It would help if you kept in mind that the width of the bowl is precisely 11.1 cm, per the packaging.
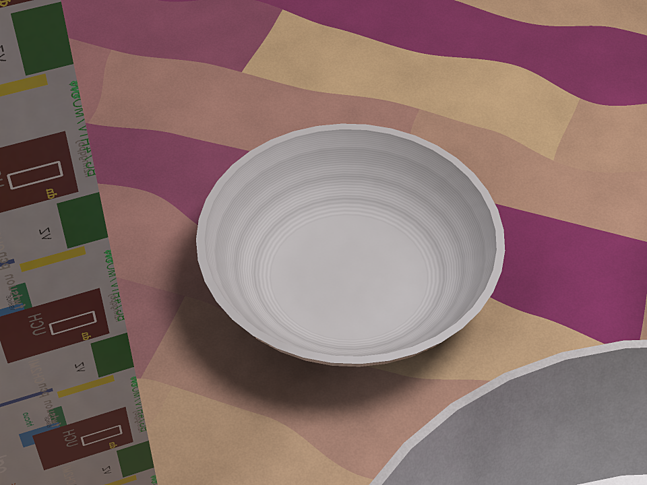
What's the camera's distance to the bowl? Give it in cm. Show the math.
Real size ≈ 11.1 cm, as given
Opposite edges: (197, 245), (504, 245)
Size in the image = 504 − 197 = 307 px
Focal length ≈ 1280 px
Depth = focal length × real size ÷ size in the image = 1280 × 11.1 ÷ 307 = 46.3 cm
